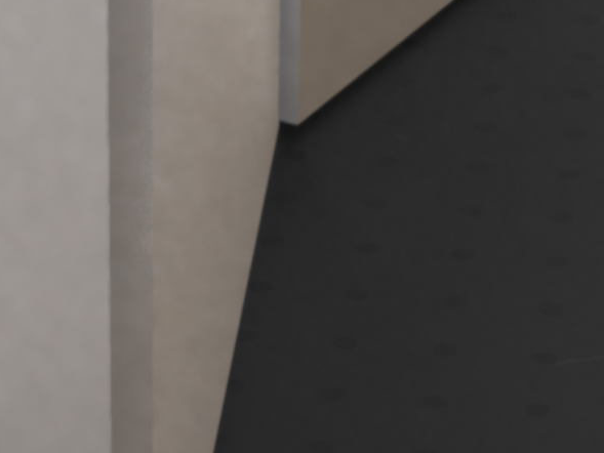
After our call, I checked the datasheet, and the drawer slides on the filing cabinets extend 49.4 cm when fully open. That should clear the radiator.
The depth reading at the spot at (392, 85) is 98.9 cm.
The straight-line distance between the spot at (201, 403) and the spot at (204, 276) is 2.9 cm.
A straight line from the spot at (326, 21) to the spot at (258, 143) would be 6.7 cm long.
